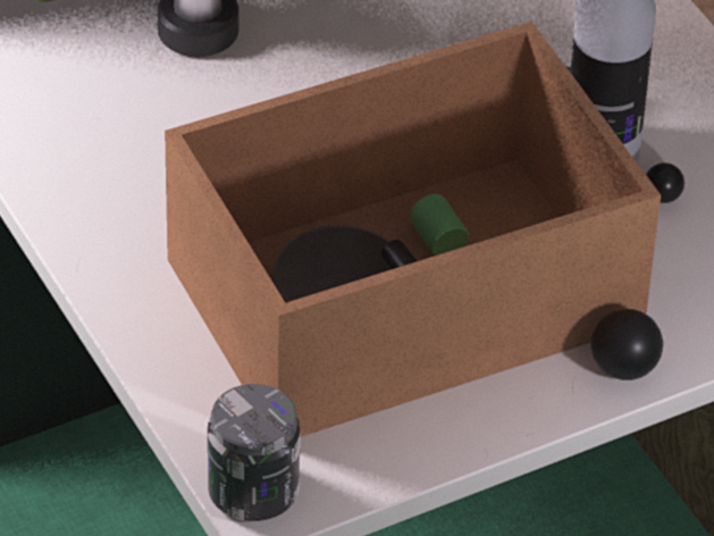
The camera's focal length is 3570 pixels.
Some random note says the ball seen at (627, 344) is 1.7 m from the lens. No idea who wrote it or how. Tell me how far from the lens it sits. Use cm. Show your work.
Real size: about 6.4 cm
Opposite edges: (591, 344), (662, 344)
Apparent size = 662 - 591 = 71 px
Depth = focal length * real size / apparent size = 3570 * 6.4 / 71 = 321.8 cm
